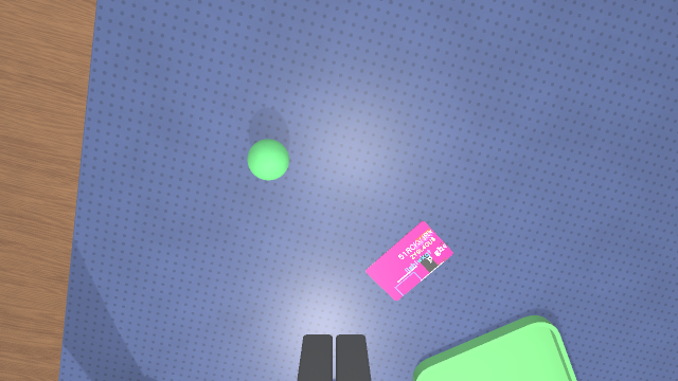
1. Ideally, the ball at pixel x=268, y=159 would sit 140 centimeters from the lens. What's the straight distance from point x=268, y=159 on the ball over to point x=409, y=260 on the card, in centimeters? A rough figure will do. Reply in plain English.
In the real scene, point x=268, y=159 on the ball and point x=409, y=260 on the card are separated by 19 centimeters, point to point.
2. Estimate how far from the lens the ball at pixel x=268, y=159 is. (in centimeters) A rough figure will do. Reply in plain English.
The ball at pixel x=268, y=159 has a depth from the camera of 33 centimeters.
